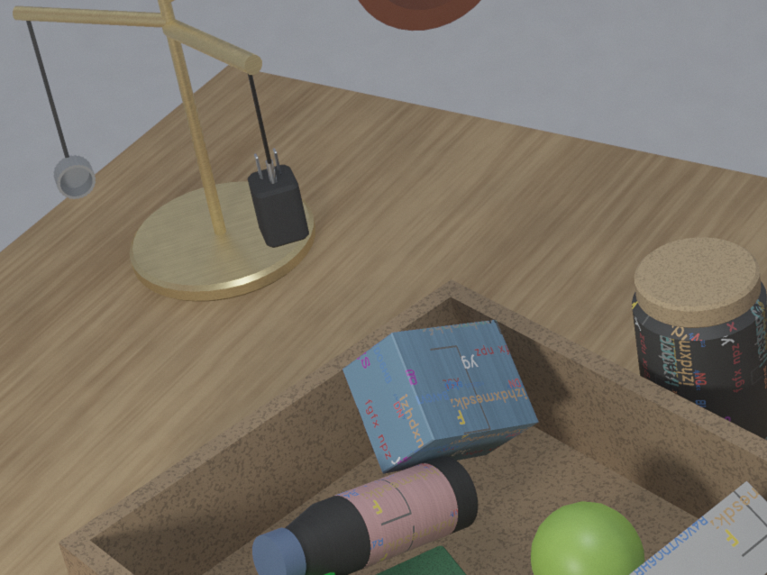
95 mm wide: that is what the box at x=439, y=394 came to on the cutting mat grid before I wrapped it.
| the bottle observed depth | 1123 mm |
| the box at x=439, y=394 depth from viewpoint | 1158 mm |
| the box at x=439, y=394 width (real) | 95 mm |
